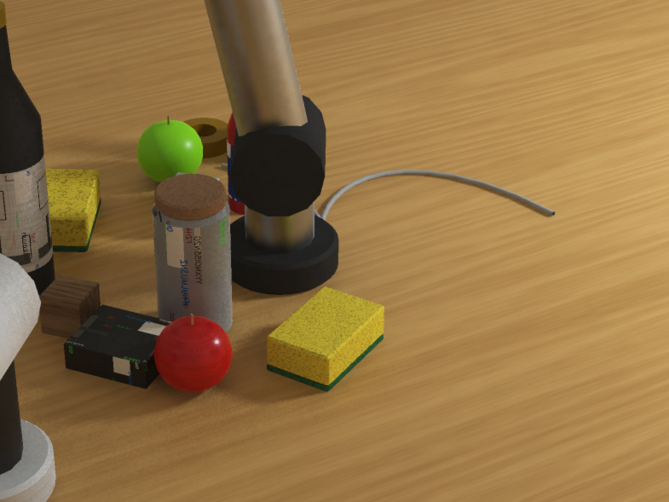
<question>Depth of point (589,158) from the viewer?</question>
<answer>I'd estimate 1.9 meters.</answer>
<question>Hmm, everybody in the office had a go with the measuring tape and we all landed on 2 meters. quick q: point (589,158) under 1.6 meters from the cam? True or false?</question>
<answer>False.</answer>
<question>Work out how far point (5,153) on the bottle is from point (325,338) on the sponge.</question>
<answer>I get 0.4 meters.</answer>
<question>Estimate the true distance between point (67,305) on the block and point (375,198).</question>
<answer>Straight line: 0.4 meters.</answer>
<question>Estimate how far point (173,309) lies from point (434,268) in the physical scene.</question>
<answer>It comes to 0.3 meters.</answer>
